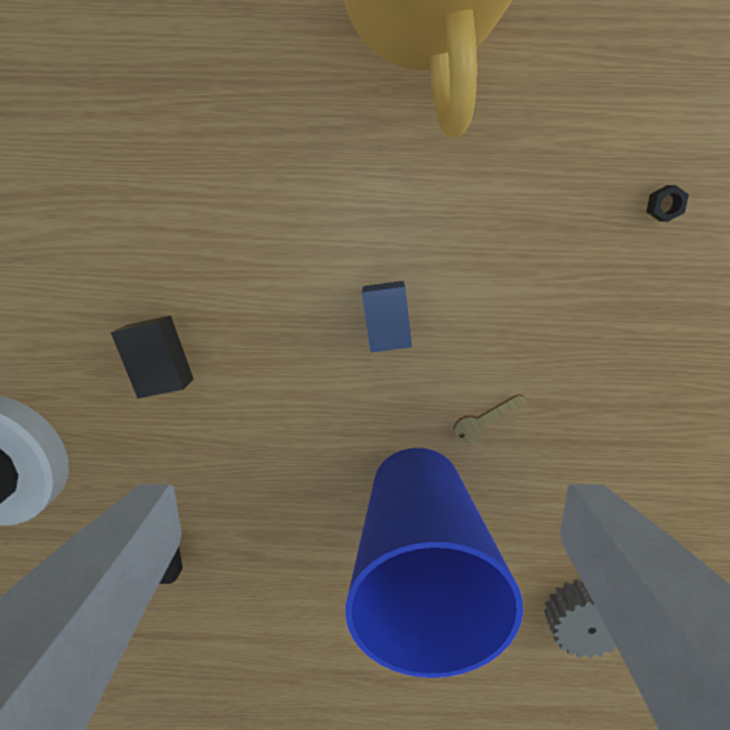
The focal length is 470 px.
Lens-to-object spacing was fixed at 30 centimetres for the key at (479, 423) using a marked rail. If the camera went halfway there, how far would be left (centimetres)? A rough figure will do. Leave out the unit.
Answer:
15
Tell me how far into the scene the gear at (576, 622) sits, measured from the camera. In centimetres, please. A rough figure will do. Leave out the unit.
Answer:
33
